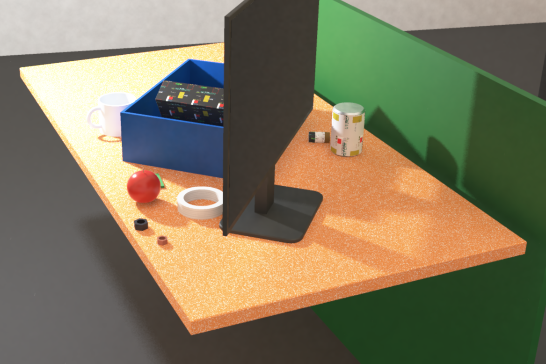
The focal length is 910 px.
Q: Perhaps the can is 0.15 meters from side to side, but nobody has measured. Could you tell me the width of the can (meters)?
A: Around 0.07 meters
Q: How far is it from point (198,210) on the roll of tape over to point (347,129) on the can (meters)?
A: Around 0.45 meters
